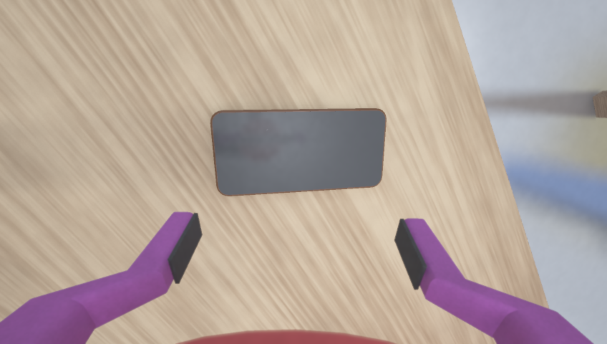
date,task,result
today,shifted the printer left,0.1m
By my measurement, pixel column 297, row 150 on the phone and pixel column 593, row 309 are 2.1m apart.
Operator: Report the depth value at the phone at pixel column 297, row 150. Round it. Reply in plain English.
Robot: The depth is 0.2m.
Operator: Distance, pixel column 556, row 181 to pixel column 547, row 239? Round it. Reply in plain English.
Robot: I get 0.28m.
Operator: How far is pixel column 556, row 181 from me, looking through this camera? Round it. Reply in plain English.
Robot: 1.15m from the camera.
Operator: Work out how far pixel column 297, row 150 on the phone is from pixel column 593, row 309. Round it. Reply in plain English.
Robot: I get 2.1m.
